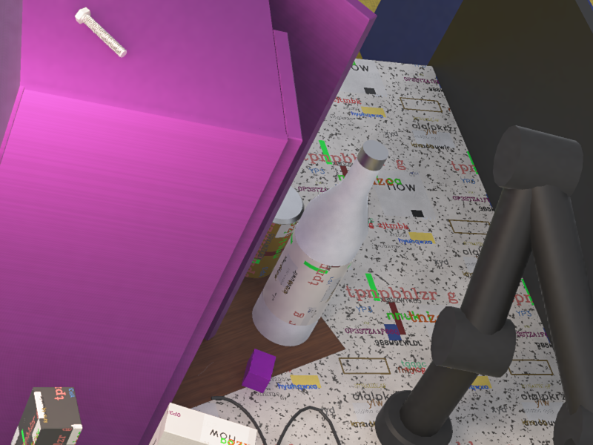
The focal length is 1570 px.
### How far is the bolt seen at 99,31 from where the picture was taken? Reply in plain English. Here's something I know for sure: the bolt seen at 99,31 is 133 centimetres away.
The bolt seen at 99,31 is at a depth of 133 centimetres.

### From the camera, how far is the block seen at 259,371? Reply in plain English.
The scene depth at the block seen at 259,371 is 180 centimetres.

